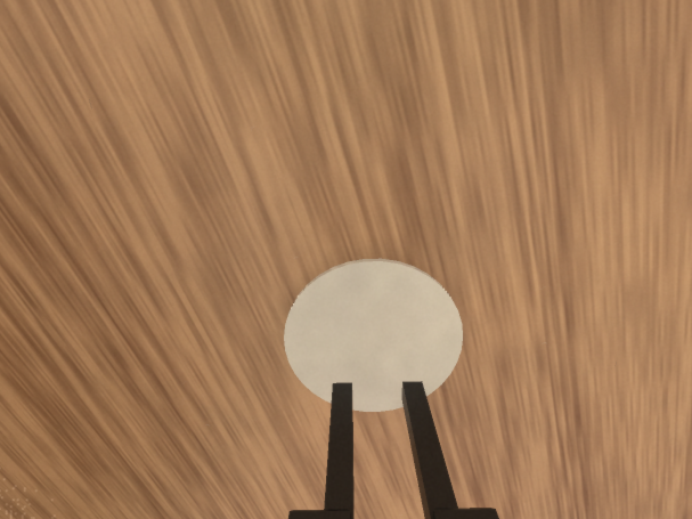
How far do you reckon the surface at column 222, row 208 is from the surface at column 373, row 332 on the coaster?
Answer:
Straight line: 10.5 cm.
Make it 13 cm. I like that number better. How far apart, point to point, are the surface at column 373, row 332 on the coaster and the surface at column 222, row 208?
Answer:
My estimate is 10.5 cm.
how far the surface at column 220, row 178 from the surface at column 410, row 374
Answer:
roughly 15.2 cm
